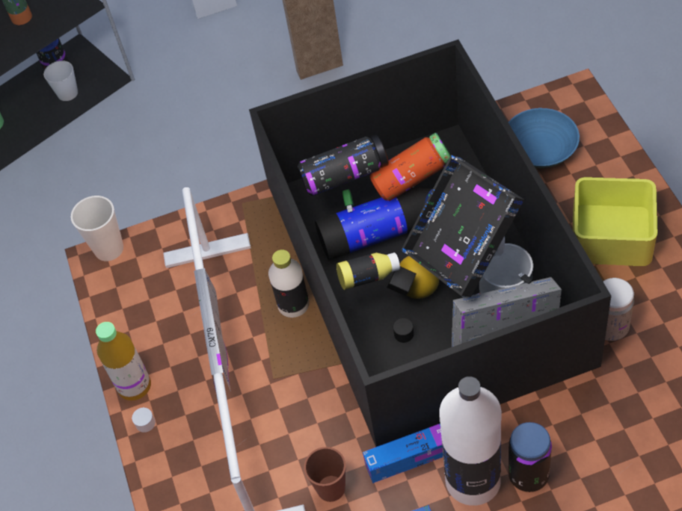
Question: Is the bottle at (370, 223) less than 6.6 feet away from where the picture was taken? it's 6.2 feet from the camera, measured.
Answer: yes

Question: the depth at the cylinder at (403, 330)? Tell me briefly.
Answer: The z-distance from the camera to the cylinder at (403, 330) is 6 feet.

